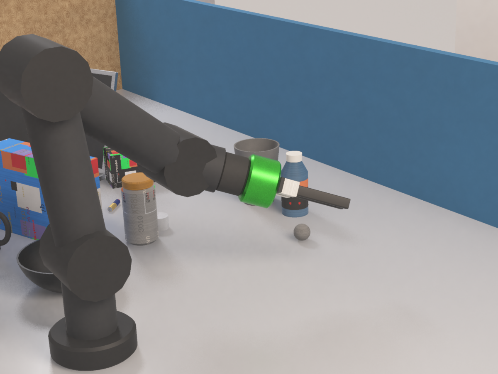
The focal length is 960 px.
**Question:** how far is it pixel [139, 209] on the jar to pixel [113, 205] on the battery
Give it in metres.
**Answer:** 0.21

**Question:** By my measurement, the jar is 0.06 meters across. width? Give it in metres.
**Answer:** 0.06

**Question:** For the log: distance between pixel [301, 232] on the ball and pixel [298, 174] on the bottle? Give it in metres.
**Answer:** 0.14

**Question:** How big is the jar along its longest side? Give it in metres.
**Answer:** 0.13

